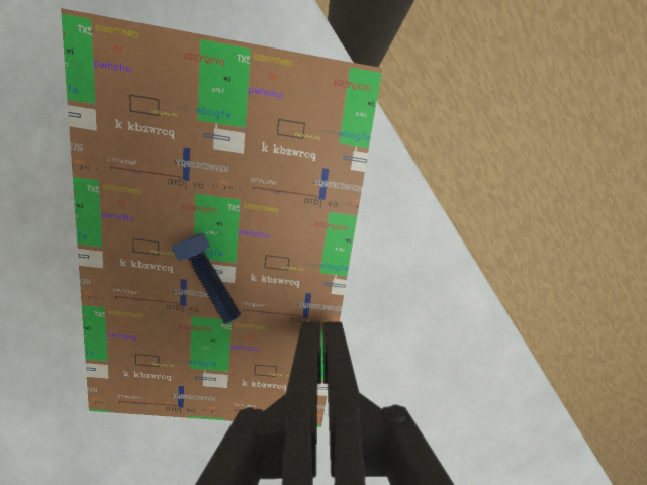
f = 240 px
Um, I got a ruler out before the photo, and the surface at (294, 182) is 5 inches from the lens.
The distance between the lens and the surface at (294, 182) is 5 inches.
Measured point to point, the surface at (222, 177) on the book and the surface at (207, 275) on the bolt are 2 inches apart.
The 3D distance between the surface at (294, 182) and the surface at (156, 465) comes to 11 inches.
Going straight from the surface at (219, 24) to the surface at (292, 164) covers 4 inches.
